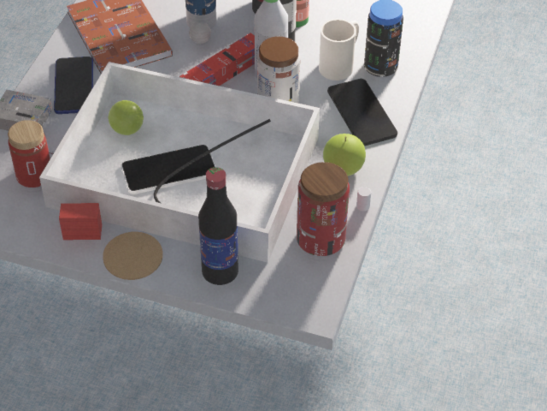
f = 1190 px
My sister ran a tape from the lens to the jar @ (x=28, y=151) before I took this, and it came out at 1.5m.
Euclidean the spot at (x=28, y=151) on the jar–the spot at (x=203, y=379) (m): 0.75
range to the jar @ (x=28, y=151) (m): 1.5
